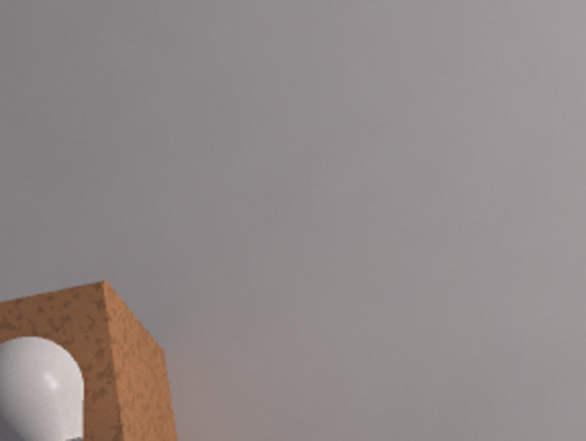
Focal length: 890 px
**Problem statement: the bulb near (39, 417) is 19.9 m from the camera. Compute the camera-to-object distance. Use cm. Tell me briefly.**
19.9 m can't be right. It looks like about 19.9 cm.

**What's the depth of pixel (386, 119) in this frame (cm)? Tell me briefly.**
About 34.5 cm from the camera.

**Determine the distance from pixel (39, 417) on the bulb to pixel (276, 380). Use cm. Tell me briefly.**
roughly 12.4 cm

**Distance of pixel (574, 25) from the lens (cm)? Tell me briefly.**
Estimated at 35.5 cm.

